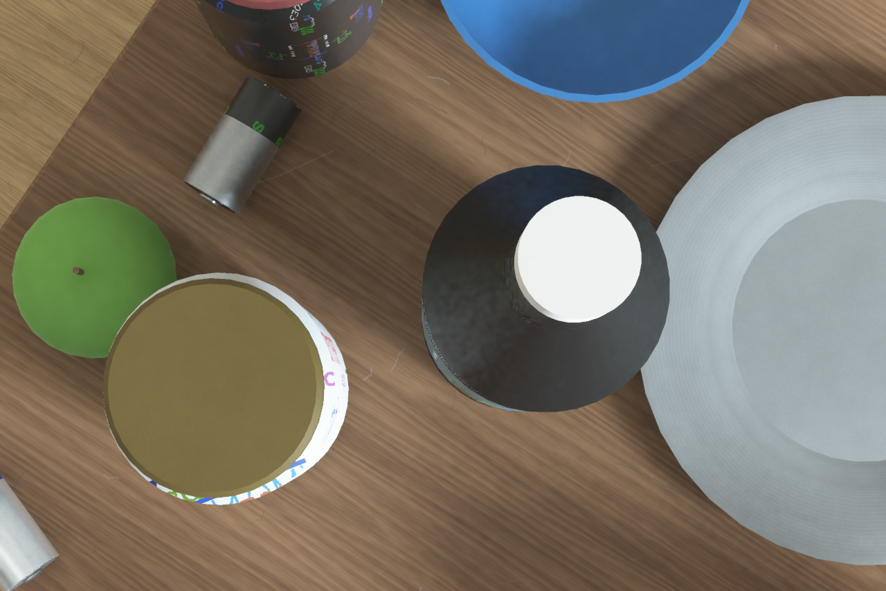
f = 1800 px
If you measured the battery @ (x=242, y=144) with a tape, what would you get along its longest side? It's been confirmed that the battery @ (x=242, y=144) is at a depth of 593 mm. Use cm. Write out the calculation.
Distance from the camera = 59.3 cm, as given
Edges: (208, 201), (275, 90)
Size in pixels = √((275 − 208)² + (201 − 90)²) = 130 px
True size = distance from the camera × size in pixels / focal length = 59.3 × 130 / 1800 = 4.3 cm
